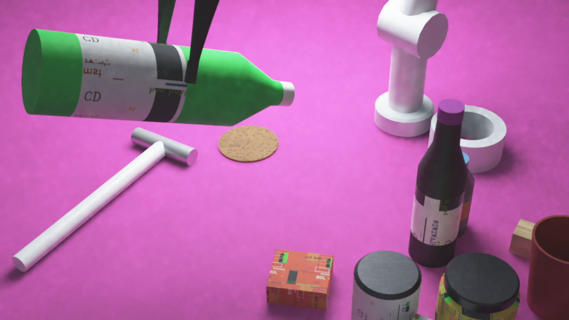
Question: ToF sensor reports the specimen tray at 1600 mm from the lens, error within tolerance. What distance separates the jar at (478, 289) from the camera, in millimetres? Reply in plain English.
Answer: The camera sees the jar at (478, 289) at a depth of 835 mm.

